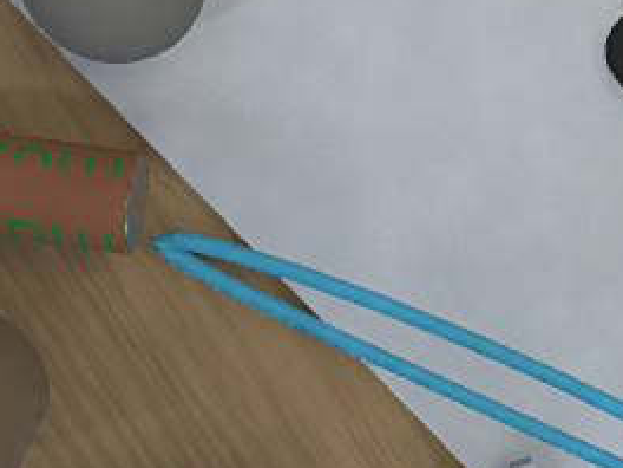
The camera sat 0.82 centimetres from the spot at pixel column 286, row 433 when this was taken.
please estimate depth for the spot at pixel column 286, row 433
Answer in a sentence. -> About 28.1 centimetres, going by the photo. Is 0.82 centimetres a typo?
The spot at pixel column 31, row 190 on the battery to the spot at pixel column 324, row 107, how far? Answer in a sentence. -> My estimate is 7.5 centimetres.
